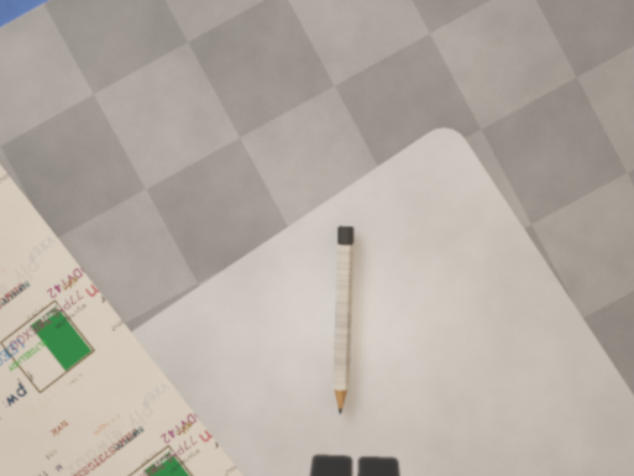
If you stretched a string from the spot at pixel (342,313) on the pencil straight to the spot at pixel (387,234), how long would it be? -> 0.05 m
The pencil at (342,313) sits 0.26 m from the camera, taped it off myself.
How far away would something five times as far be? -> 1.3 m
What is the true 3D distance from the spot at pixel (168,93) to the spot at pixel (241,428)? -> 0.18 m
